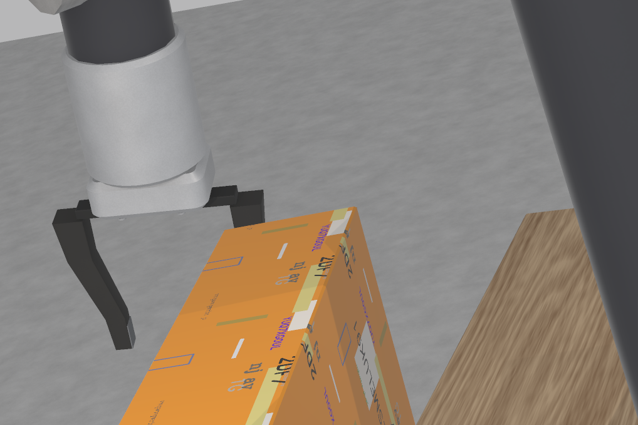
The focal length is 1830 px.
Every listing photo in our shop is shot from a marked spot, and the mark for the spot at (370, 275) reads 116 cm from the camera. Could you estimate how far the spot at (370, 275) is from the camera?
116 cm

